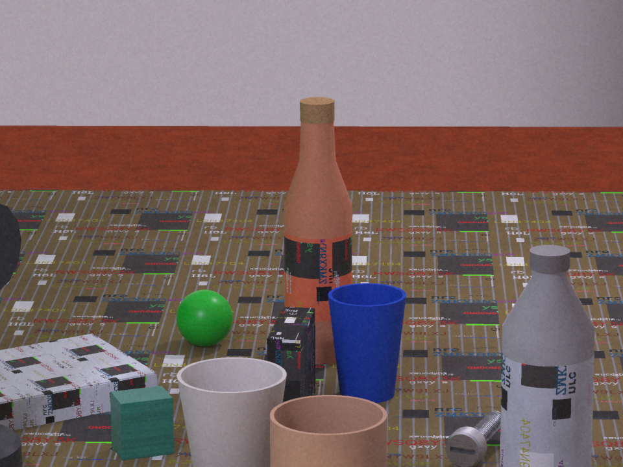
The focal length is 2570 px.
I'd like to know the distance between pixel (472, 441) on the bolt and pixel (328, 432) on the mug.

13cm

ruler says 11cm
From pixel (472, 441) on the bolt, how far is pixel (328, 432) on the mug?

11cm

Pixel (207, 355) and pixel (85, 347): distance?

10cm

